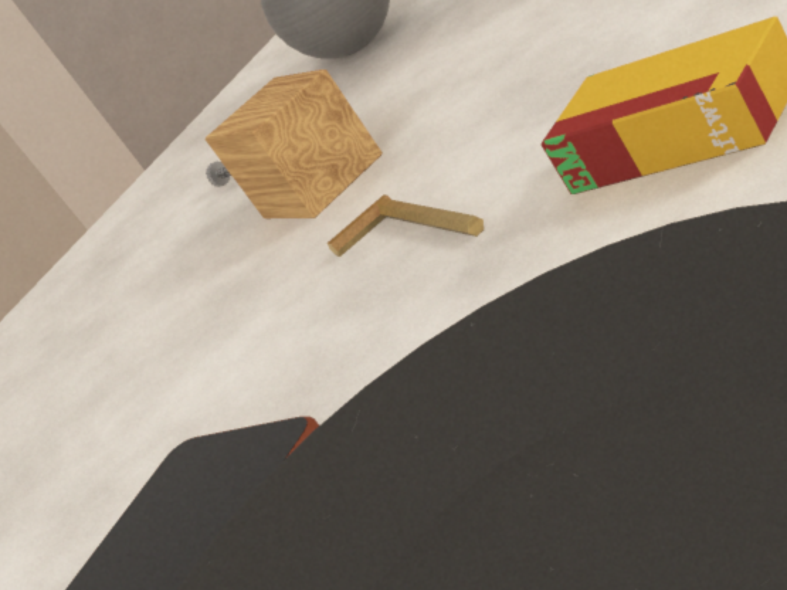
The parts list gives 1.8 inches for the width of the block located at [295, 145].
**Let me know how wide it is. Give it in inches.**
1.8 inches

